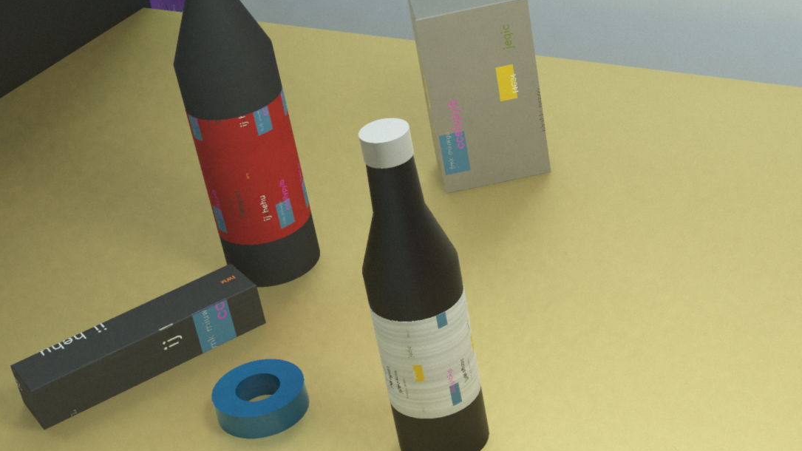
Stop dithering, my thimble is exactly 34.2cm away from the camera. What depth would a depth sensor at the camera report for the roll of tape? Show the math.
Physical size ≈ 6.5 cm
Edge pixels: (215, 410), (306, 387)
Size in the image = √((306 - 215)² + (410 - 387)²) = 94 px
Focal length ≈ 1560 px
Distance from the camera = focal length · physical size / size in the image = 1560 · 6.5 / 94 = 107.9 cm
